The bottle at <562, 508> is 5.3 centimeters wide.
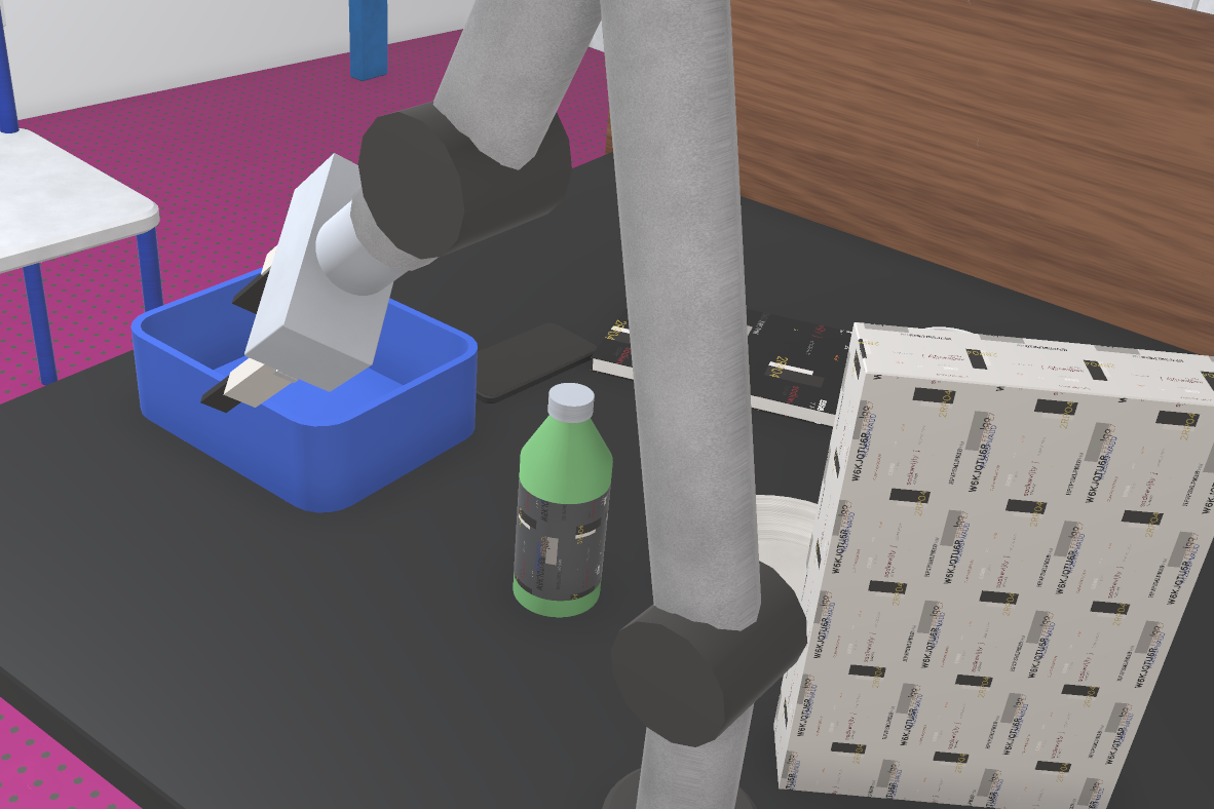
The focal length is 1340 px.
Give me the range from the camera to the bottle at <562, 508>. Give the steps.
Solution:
Actual span ≈ 5.3 cm (given)
Edges: (517, 496), (608, 503)
Span in the image = √((608 - 517)² + (503 - 496)²) = 91 px
Depth = focal length · actual span / span in the image = 1340 · 5.3 / 91 = 78.0 cm
